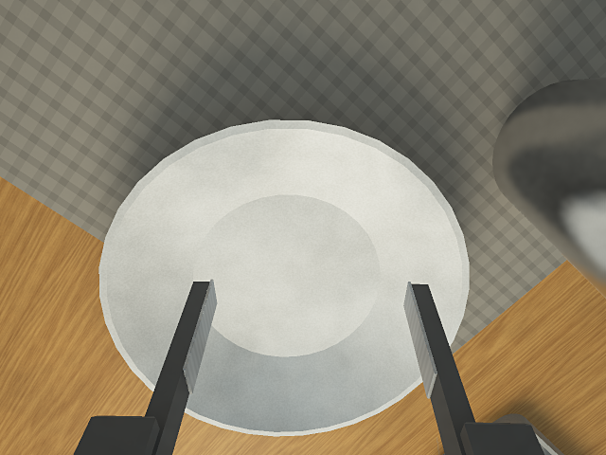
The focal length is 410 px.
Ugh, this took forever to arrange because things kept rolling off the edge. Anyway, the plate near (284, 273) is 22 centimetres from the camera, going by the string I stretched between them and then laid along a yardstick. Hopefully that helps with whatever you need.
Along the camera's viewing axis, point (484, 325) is 25 centimetres out.
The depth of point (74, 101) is 18 centimetres.
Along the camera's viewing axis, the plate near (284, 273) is 22 centimetres out.
